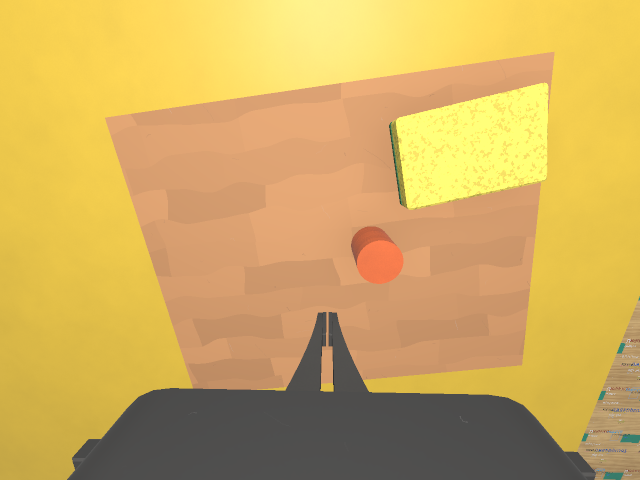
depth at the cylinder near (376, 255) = 201 millimeters.
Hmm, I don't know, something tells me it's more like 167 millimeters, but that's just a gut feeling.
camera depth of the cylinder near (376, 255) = 201 millimeters.
